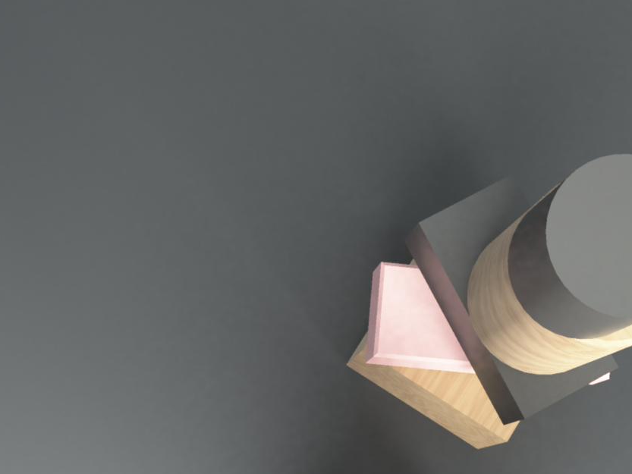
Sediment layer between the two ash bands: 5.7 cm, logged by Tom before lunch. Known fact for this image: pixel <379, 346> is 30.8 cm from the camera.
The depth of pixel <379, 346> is 30.8 cm.
